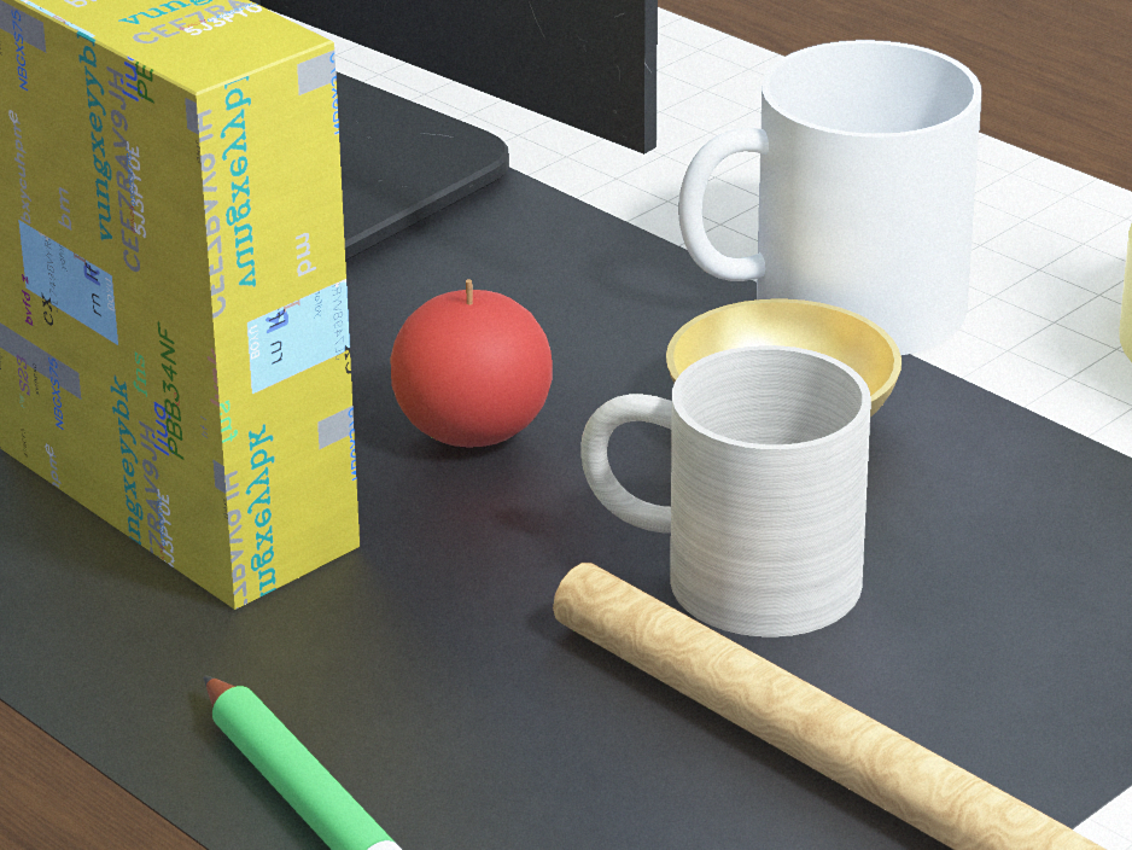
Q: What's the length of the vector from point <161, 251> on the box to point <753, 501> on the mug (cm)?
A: Around 23 cm.
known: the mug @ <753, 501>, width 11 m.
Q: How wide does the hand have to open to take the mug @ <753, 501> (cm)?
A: About 11 cm, going by the photo. Is 11 m a typo?
